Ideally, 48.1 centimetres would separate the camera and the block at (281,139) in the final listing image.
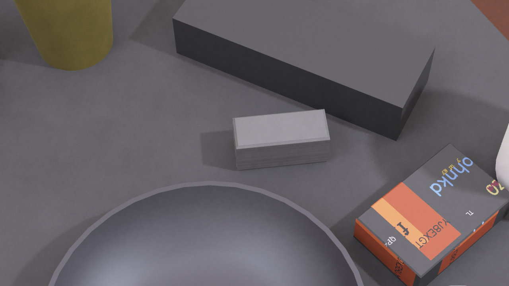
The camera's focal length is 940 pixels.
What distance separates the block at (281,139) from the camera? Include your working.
True span ≈ 3.3 cm
Edge pixels: (279, 113), (284, 165)
Span in the image = √((284 − 279)² + (165 − 113)²) = 52 px
Distance = focal length × true span ÷ span in the image = 940 × 3.3 ÷ 52 = 59.7 cm
